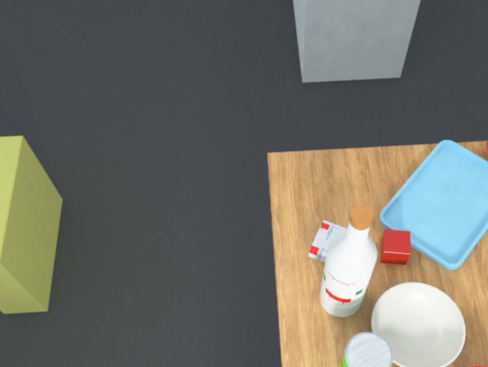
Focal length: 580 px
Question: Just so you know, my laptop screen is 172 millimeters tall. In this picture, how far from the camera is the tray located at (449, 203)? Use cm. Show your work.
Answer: Actual span ≈ 17.8 cm
Endpoints: (412, 175), (486, 230)
Span in the image = √((486 − 412)² + (230 − 175)²) = 92 px
Distance from the camera = focal length × actual span ÷ span in the image = 580 × 17.8 ÷ 92 = 112.2 cm
